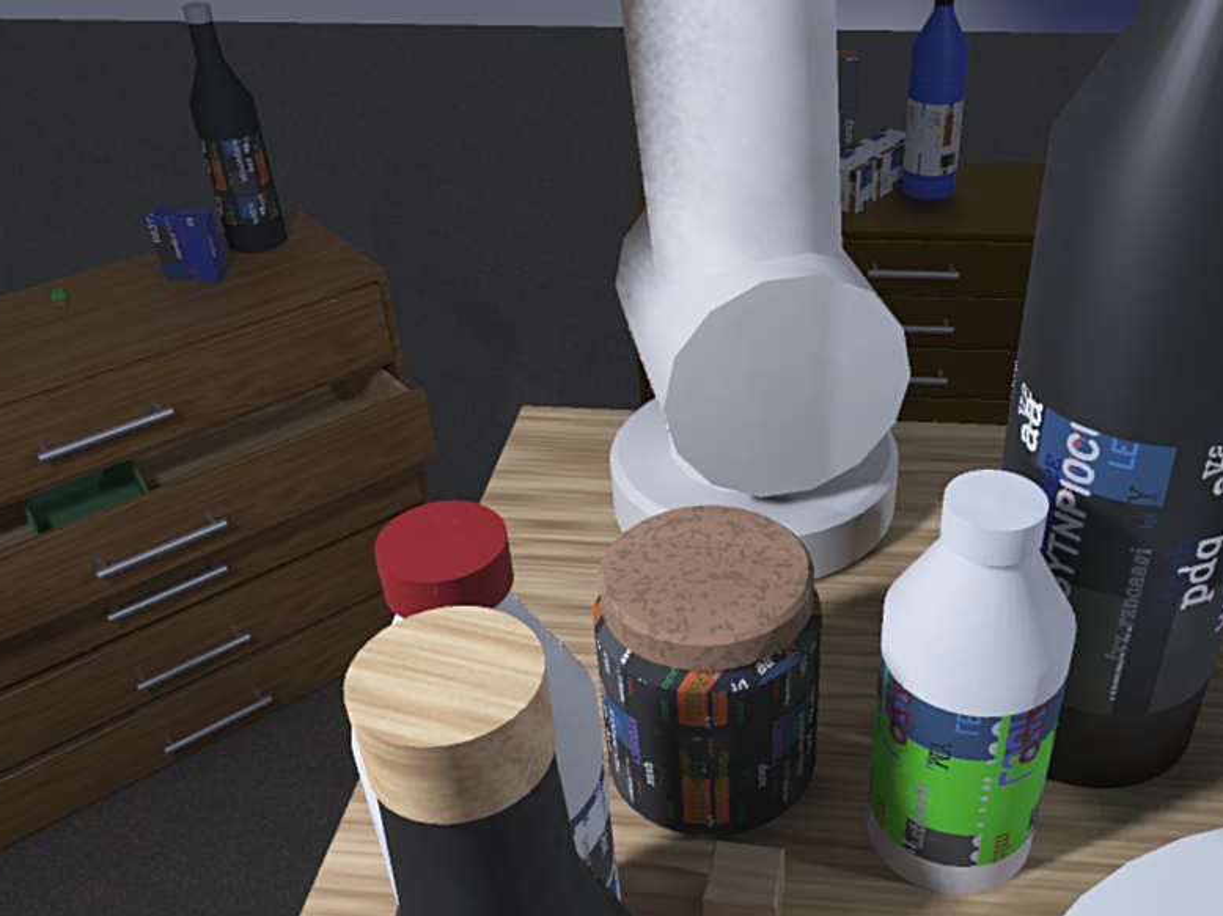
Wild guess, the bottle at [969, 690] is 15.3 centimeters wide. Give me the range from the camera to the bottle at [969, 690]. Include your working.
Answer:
Actual size: about 5.6 cm
Edges: (879, 668), (1061, 694)
Size in the image = sqrt((1061 - 879)^2 + (694 - 668)^2) = 184 px
Focal length: about 1210 px
Depth = focal length * actual size / size in the image = 1210 * 5.6 / 184 = 36.8 cm
